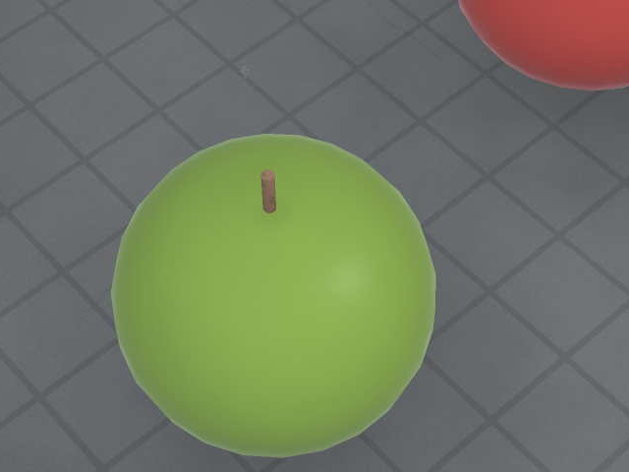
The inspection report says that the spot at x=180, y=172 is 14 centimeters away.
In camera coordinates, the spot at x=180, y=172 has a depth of 14 centimeters.
